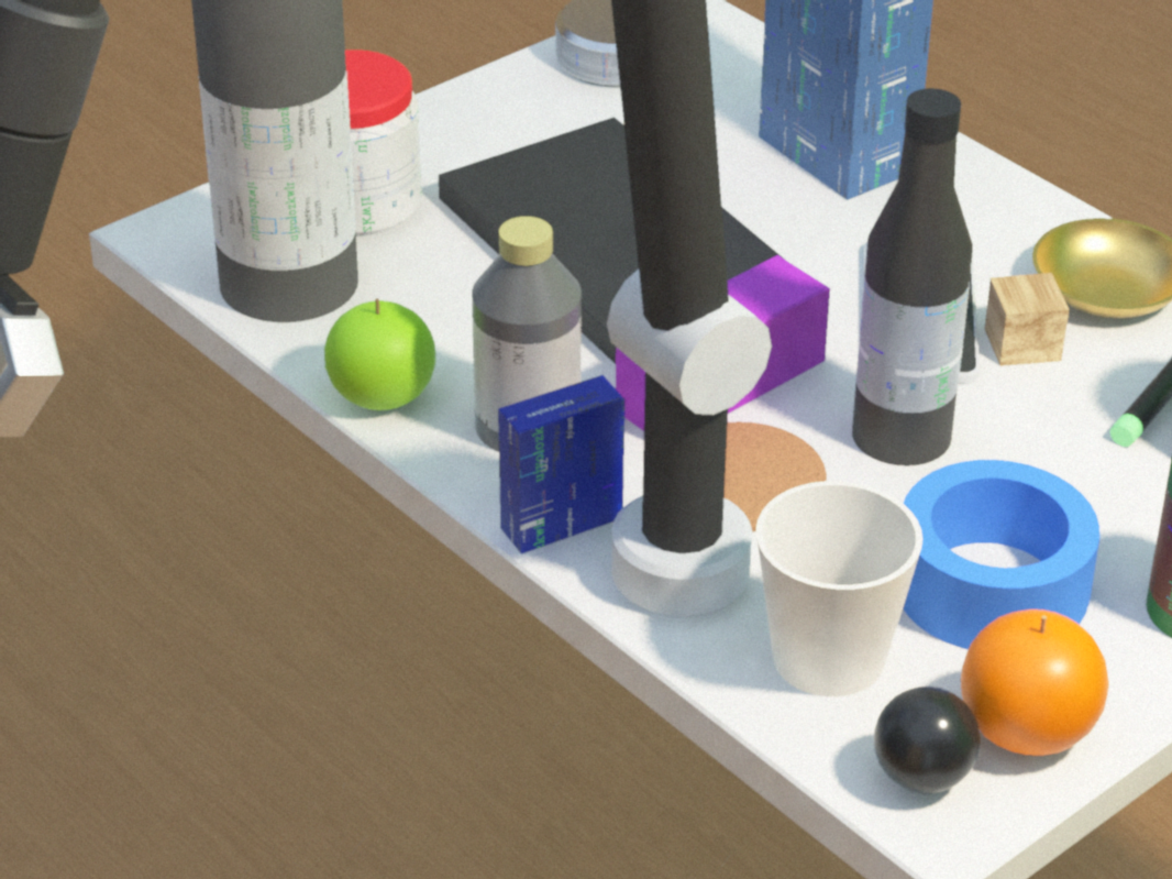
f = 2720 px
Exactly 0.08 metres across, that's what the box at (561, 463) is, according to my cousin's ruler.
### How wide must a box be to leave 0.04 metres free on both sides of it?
0.16 metres

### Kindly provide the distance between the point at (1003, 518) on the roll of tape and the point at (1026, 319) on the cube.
0.19 metres

